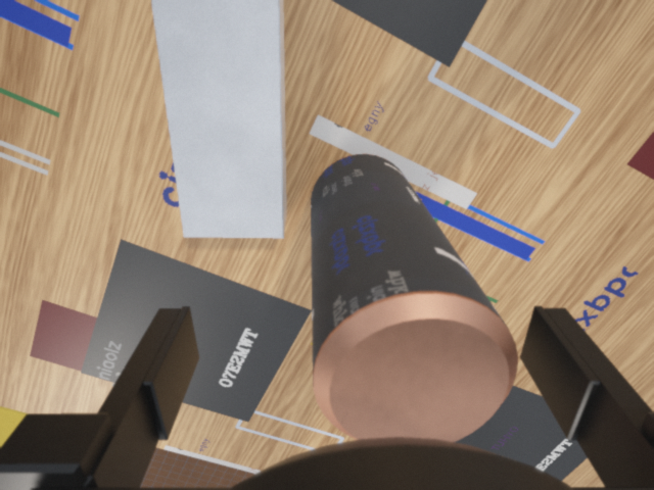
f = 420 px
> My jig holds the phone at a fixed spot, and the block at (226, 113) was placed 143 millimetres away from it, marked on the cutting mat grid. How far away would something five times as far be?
715 millimetres
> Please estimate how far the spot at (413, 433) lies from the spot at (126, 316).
168 millimetres
